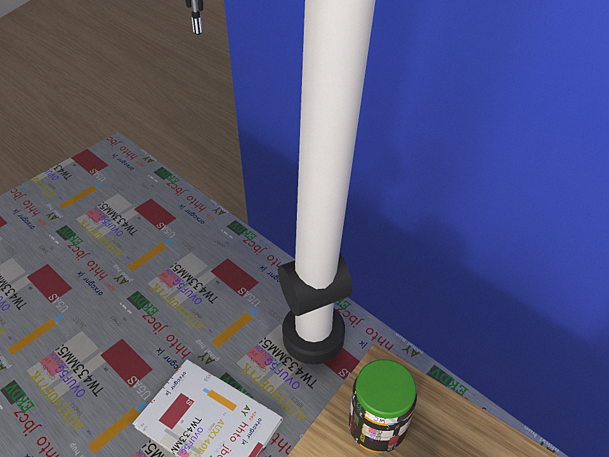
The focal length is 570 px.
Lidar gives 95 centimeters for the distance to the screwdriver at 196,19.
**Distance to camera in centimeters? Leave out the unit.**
95

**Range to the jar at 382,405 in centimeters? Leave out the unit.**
69.3

